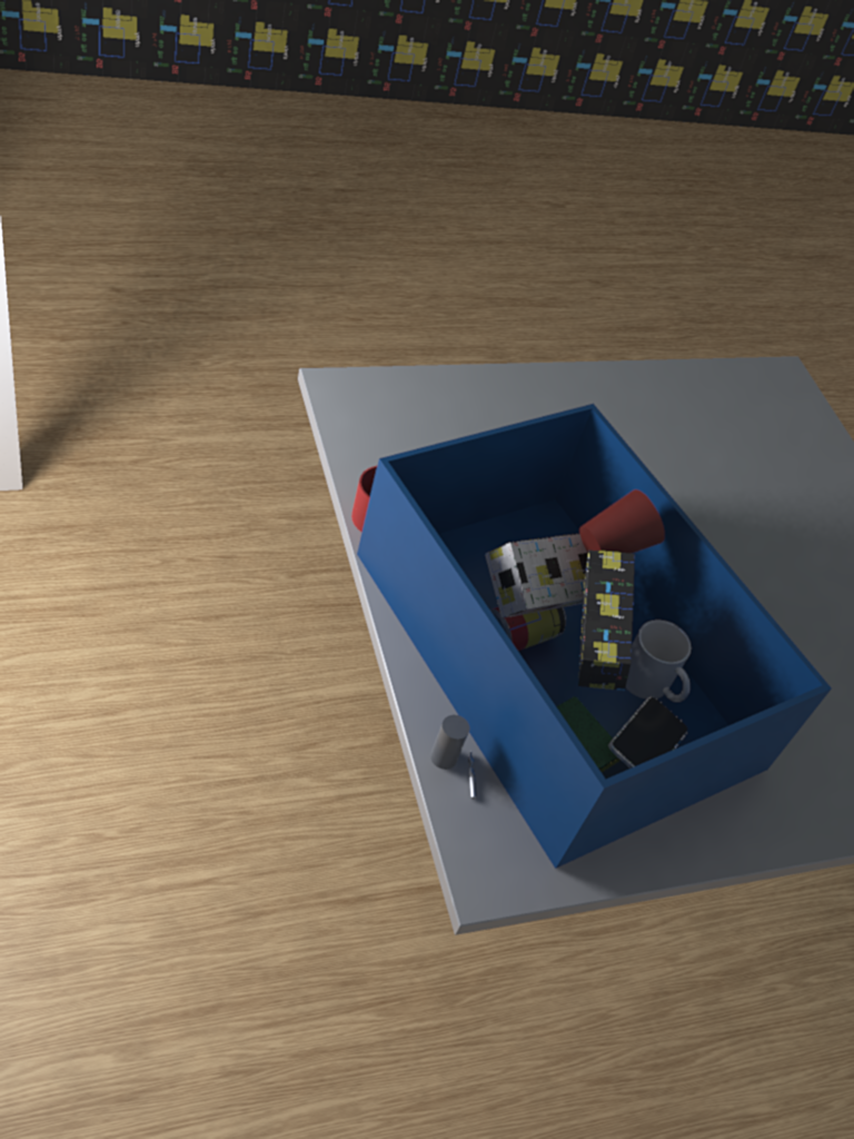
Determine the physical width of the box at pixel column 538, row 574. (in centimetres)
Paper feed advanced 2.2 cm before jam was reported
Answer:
11 cm
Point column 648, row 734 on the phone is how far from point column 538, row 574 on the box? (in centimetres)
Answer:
29 cm
